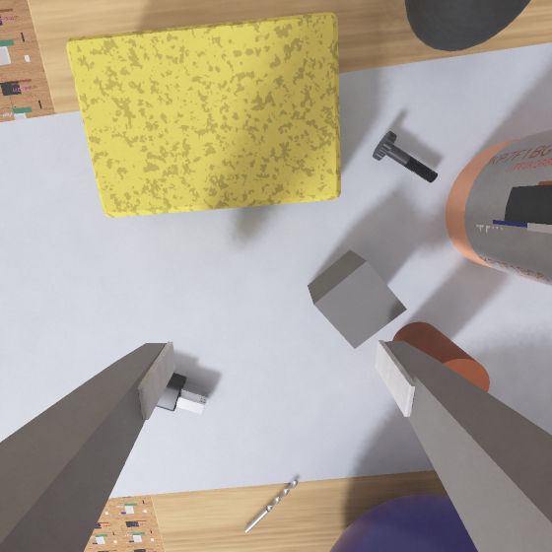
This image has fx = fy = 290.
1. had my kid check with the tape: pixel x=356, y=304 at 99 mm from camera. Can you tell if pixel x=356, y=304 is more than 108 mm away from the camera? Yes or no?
No.
